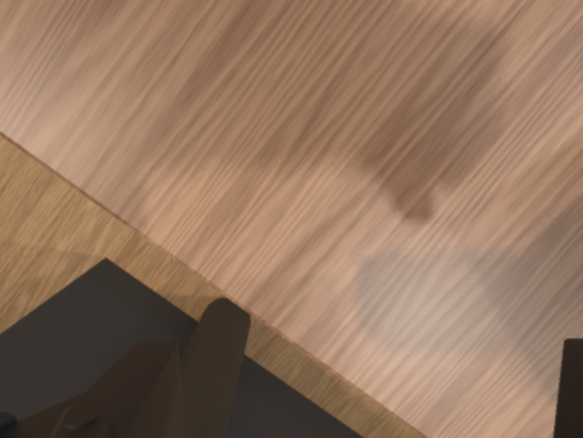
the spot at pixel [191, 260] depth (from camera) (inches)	6.1
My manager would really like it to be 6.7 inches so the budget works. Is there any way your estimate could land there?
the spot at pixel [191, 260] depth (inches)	6.1
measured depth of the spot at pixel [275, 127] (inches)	5.7
